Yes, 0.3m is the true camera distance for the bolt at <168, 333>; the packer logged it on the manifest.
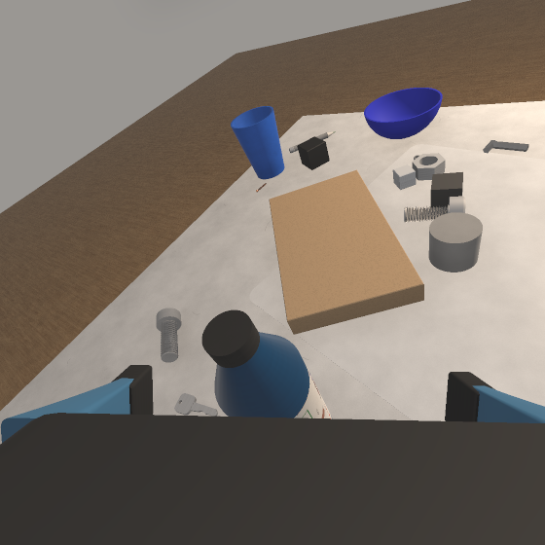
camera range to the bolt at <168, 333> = 0.3m
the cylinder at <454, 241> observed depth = 0.25m
